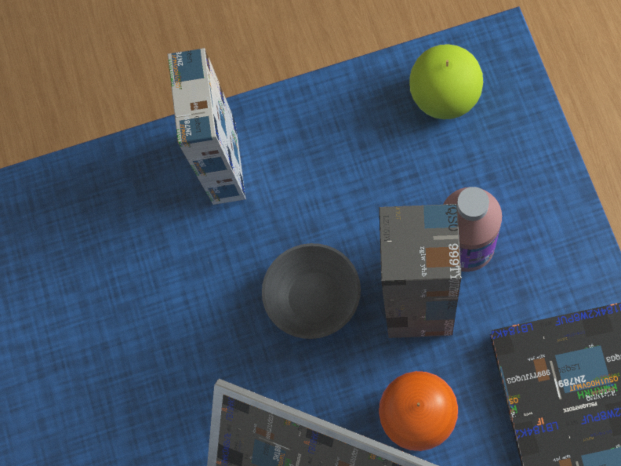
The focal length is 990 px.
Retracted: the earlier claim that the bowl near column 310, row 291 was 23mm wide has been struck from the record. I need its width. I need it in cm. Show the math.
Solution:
Distance from the camera ≈ 104.0 cm
Endpoints: (267, 312), (354, 269)
Span in the image = √((354 − 267)² + (312 − 269)²) = 97 px
True span = distance from the camera × span in the image ÷ focal length = 104.0 × 97 ÷ 990 = 10.2 cm
